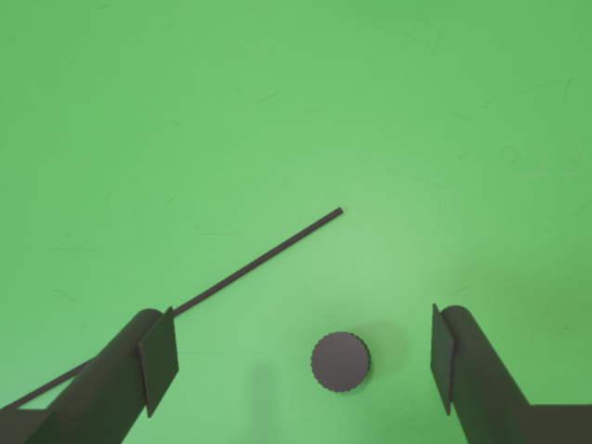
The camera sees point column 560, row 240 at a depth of 21 cm.
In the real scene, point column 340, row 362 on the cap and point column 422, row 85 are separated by 14 cm, point to point.
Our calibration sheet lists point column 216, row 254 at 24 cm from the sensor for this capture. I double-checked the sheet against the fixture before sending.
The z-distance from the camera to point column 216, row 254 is 24 cm.
